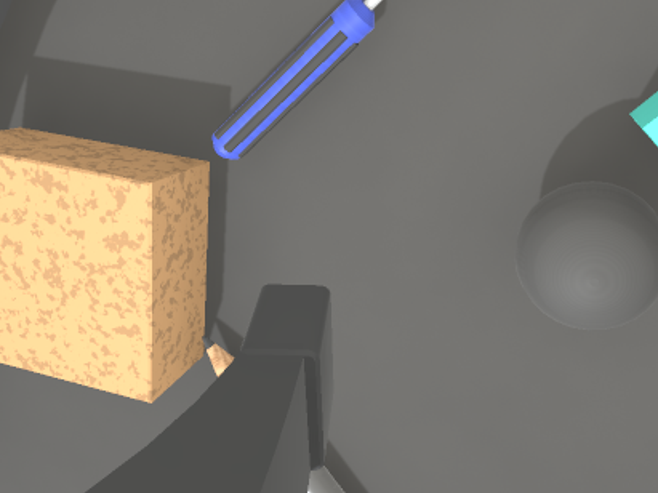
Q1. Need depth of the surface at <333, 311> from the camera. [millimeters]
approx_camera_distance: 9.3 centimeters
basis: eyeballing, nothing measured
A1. 234

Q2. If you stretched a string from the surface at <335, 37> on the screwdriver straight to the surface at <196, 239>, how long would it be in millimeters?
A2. 90

